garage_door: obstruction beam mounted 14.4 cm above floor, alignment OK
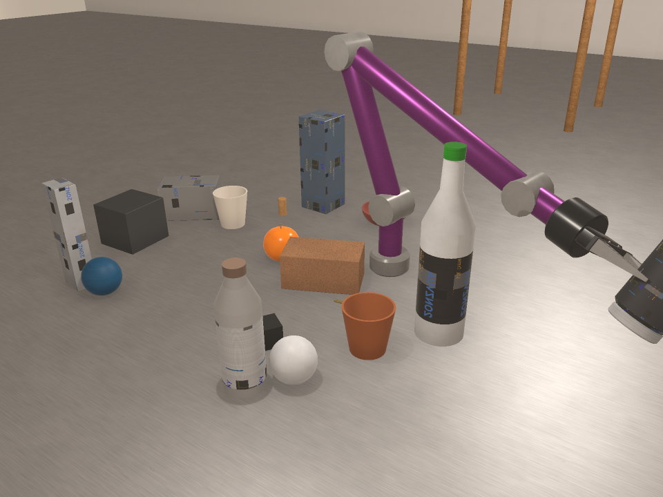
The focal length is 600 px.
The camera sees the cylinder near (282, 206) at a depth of 132.1 cm.
